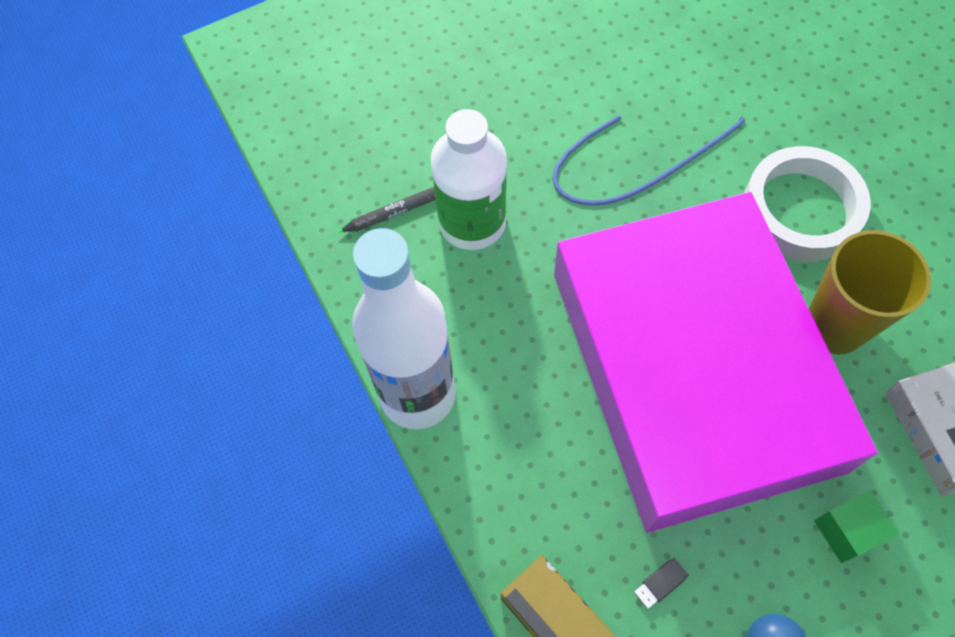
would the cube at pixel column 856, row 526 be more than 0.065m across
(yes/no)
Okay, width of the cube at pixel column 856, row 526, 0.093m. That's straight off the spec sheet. yes
